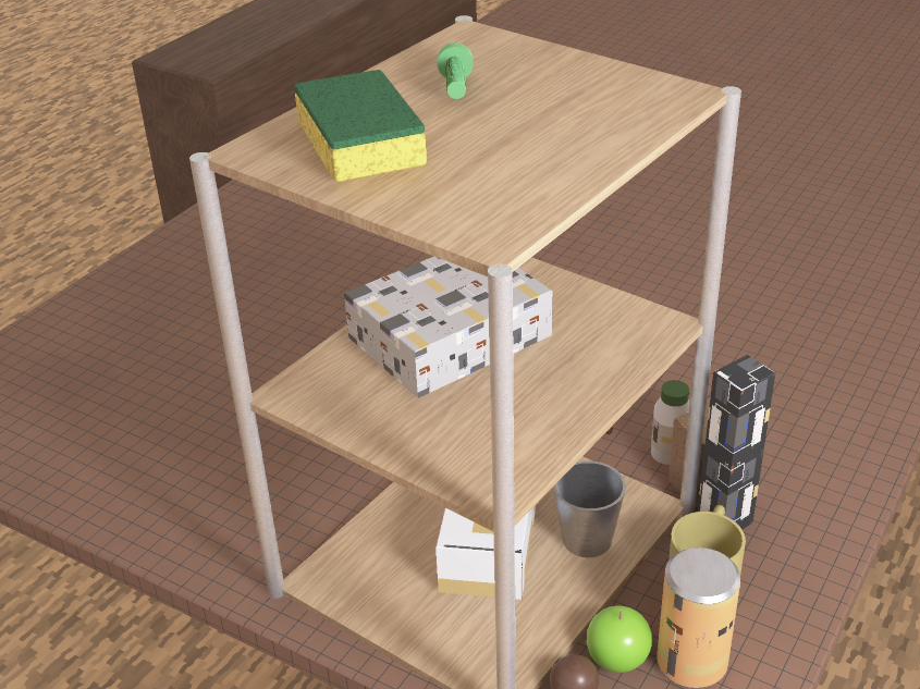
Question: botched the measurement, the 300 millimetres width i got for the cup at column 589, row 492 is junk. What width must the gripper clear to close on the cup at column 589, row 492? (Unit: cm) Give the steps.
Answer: Depth ~ 120.5 cm
Edge pixels: (555, 500), (617, 516)
Size in pixels = sqrt((617 - 555)**2 + (516 - 500)**2) = 64 px
Focal length ~ 1230 px
Real size = depth * size in pixels / focal length = 120.5 * 64 / 1230 = 6.3 cm
